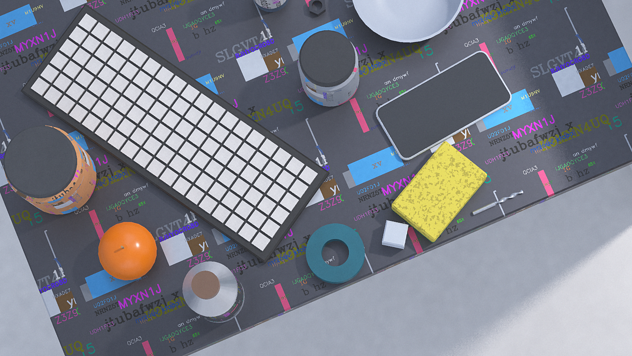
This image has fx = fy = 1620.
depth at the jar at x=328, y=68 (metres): 1.81
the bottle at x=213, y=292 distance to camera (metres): 1.74
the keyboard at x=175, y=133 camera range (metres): 1.9
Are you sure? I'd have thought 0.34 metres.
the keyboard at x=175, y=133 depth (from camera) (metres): 1.9
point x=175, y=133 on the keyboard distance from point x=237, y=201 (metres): 0.11
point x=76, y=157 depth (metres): 1.8
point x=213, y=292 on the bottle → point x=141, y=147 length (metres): 0.25
